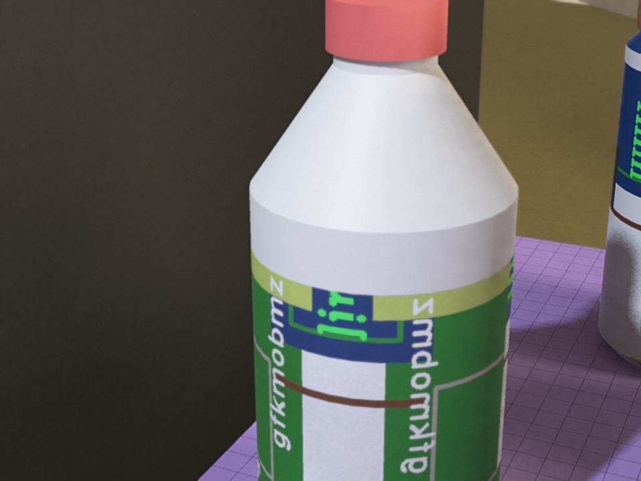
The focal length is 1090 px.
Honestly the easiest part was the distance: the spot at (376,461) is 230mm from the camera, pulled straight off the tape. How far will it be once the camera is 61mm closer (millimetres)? 169mm
